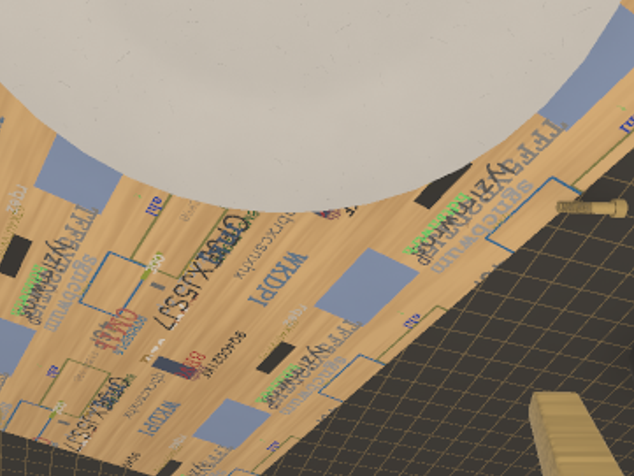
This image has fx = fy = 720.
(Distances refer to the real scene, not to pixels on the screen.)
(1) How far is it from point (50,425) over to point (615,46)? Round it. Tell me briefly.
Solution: Estimated: 43 centimetres.
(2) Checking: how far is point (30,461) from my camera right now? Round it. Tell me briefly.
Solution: Maybe 54 centimetres.
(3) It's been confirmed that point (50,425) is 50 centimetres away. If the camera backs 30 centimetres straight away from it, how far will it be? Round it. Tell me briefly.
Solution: It works out to 80 centimetres.
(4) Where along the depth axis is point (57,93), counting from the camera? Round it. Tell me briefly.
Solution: It's 31 centimetres away.
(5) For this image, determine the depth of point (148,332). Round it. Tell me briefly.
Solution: 43 centimetres from the camera.
